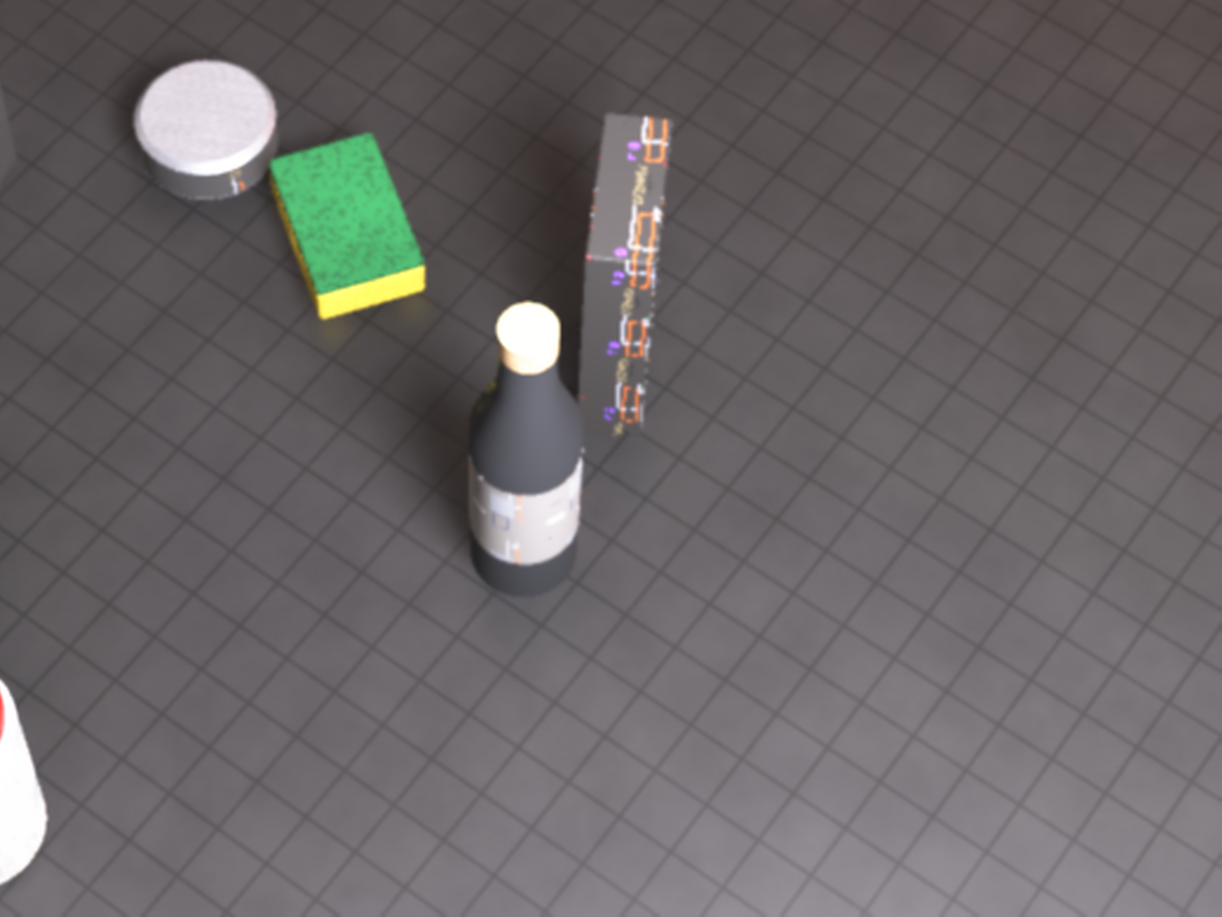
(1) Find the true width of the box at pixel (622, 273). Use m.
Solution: 0.04 metres
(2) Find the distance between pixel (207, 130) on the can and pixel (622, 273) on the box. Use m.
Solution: 0.33 metres
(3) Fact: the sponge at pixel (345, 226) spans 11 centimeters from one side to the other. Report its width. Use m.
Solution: 0.11 metres
